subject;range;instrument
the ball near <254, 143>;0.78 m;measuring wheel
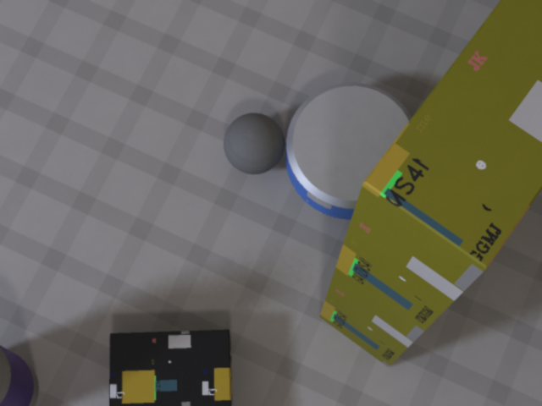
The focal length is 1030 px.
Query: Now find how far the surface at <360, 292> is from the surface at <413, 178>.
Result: I get 0.192 m.
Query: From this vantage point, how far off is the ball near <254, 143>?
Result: 0.78 m from the camera.
